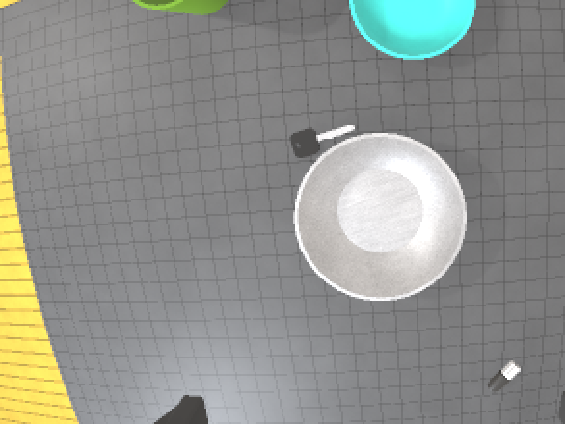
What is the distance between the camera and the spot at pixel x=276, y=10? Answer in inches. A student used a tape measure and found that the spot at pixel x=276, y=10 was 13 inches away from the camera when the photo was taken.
The z-distance from the camera to the spot at pixel x=276, y=10 is 13 inches.
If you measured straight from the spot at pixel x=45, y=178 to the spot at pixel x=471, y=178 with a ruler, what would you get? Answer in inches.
A string stretched from the spot at pixel x=45, y=178 to the spot at pixel x=471, y=178 would measure 13.8 inches.
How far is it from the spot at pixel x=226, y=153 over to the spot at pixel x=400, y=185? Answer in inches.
A straight line from the spot at pixel x=226, y=153 to the spot at pixel x=400, y=185 would be 5.1 inches long.
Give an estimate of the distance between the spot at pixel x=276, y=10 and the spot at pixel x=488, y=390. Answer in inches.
Measured in 3D, the distance from the spot at pixel x=276, y=10 to the spot at pixel x=488, y=390 is 13.5 inches.
